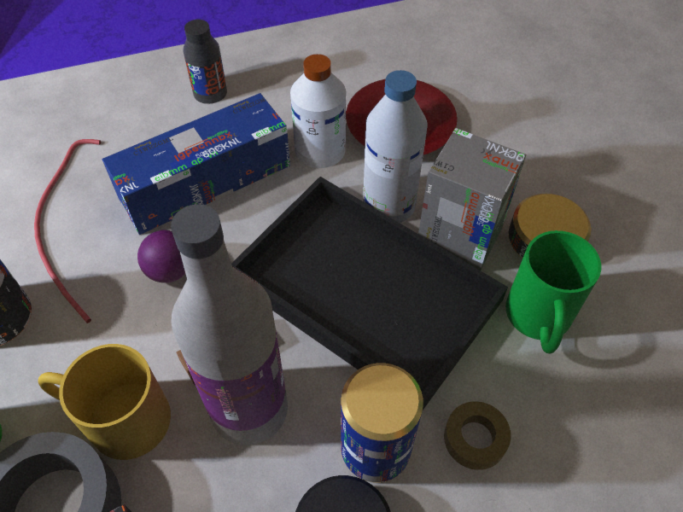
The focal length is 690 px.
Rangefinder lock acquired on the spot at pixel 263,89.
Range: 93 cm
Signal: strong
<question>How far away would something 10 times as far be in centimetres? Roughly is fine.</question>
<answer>930 cm</answer>
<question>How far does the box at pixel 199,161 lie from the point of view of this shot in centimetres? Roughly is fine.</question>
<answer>roughly 76 cm</answer>
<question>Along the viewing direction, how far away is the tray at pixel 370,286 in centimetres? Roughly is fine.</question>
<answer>roughly 75 cm</answer>
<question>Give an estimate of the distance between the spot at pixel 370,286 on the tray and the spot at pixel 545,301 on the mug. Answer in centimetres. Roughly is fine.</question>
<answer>roughly 19 cm</answer>
